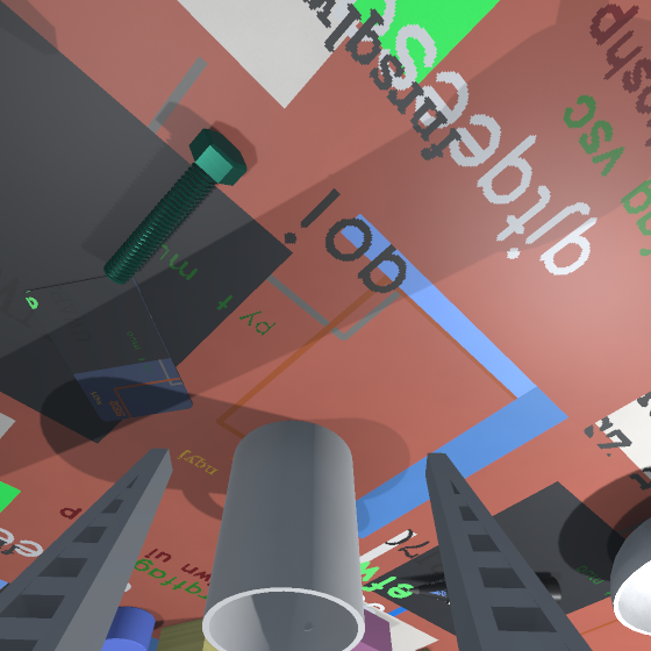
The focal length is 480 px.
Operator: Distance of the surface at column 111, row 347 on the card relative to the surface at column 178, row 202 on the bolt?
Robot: Roughly 3.7 inches
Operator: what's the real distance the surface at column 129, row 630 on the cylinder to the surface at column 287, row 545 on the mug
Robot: Roughly 9.9 inches
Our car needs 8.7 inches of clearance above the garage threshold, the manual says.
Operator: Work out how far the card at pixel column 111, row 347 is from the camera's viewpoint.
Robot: Roughly 9.6 inches
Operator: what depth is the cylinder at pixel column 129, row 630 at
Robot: Roughly 14.6 inches
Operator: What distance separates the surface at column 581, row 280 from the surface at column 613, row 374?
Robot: Roughly 2.6 inches
